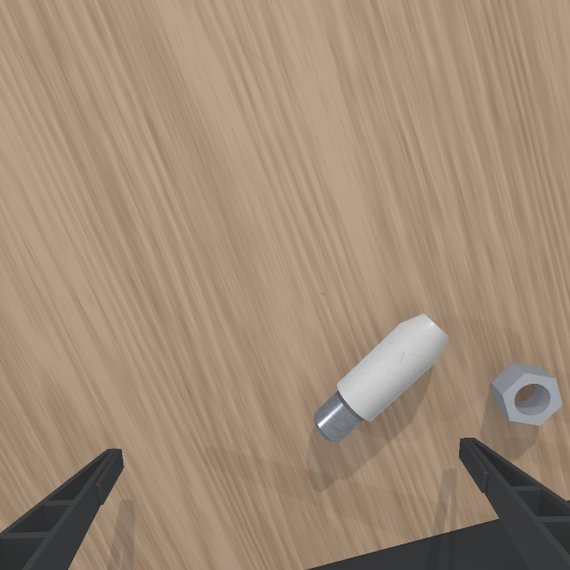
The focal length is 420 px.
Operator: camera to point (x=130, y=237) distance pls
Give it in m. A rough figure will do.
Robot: roughly 0.13 metres
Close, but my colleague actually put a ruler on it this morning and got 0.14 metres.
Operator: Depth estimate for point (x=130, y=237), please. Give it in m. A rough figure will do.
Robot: 0.14 metres
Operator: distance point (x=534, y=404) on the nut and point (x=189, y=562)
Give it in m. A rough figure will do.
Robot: roughly 0.14 metres
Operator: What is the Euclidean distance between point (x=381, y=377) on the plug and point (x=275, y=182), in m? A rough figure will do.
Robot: roughly 0.07 metres
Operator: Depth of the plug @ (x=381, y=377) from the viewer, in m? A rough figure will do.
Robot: roughly 0.13 metres
